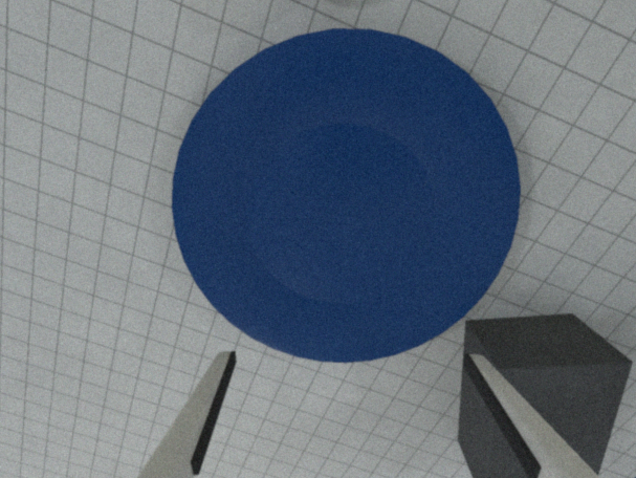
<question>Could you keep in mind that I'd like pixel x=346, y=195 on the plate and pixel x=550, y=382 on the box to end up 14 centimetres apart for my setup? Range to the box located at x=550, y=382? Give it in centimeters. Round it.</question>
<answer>About 20 centimetres</answer>
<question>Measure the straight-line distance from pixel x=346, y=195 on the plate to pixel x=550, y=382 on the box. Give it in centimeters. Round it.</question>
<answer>About 18 centimetres</answer>
